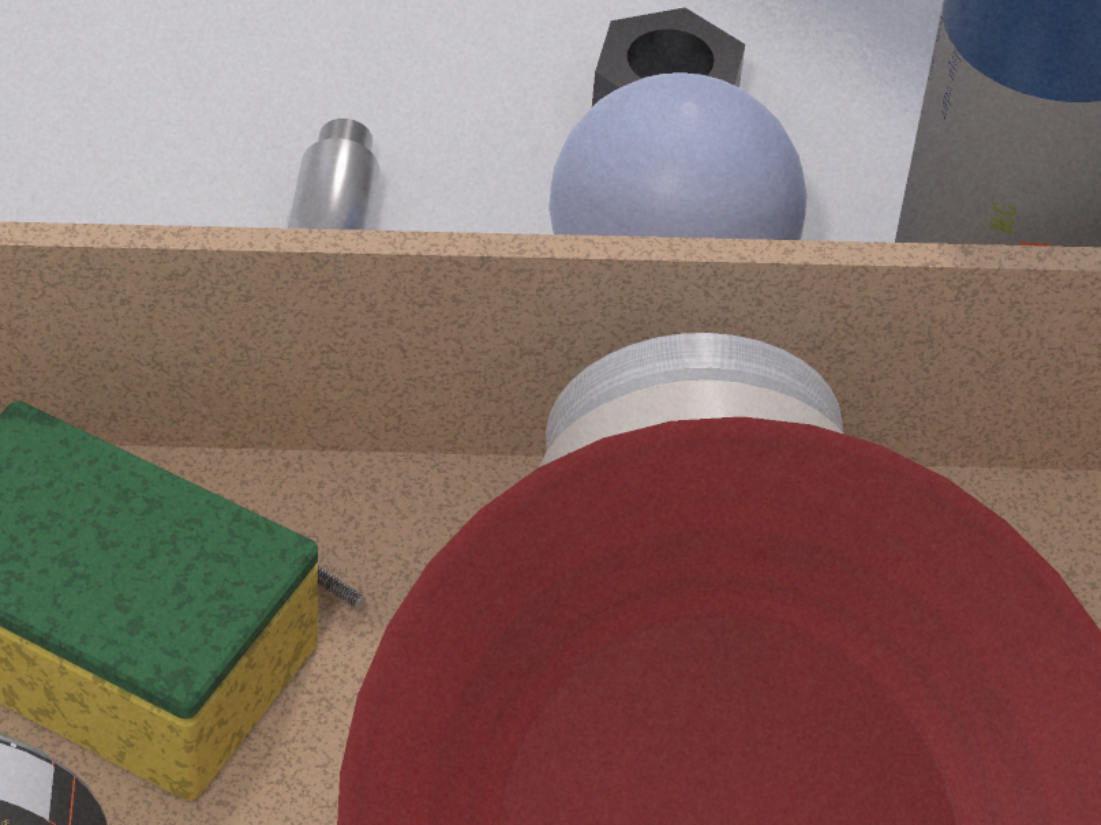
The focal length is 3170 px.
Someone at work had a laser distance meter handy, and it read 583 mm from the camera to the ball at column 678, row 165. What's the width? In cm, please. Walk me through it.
Distance from the camera = 58.3 cm (from the question)
Edge pixels: (561, 152), (798, 157)
Size in the image = sqrt((798 - 561)^2 + (157 - 152)^2) = 237 px
Actual size = distance from the camera * size in the image / focal length = 58.3 * 237 / 3170 = 4.4 cm
